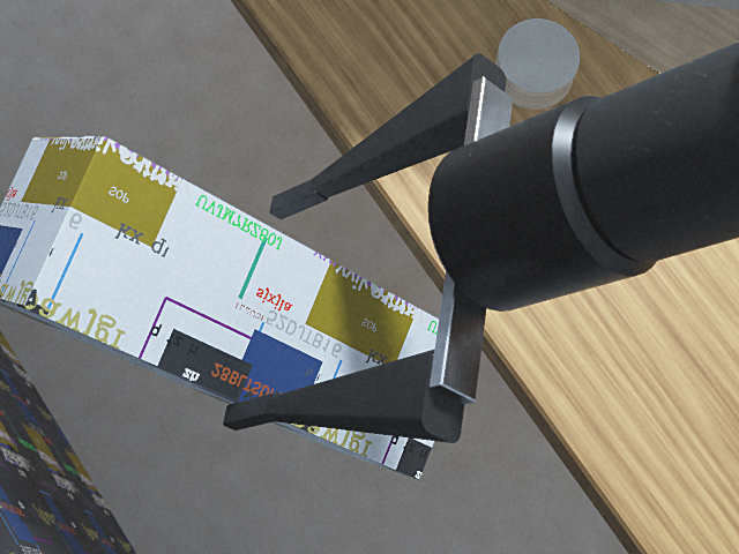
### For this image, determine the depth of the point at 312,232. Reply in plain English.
I'd say 143.7 centimeters.

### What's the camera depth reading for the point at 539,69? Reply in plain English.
Maybe 64.7 centimeters.

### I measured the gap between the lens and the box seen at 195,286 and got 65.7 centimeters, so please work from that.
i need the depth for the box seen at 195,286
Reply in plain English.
It's 65.7 centimeters.

